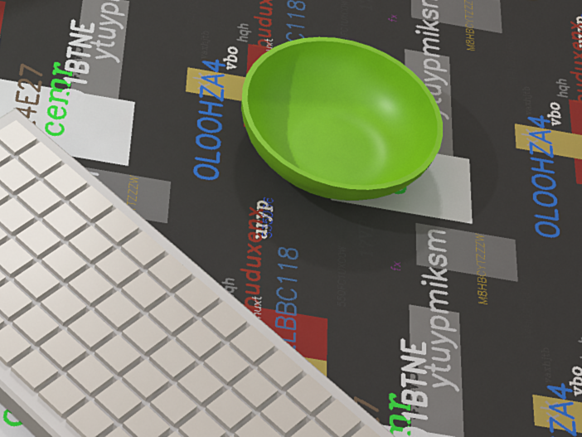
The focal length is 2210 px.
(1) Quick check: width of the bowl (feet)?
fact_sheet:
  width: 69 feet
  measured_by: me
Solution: That 69 feet doesn't fit this picture. I'd estimate 0.4 feet.
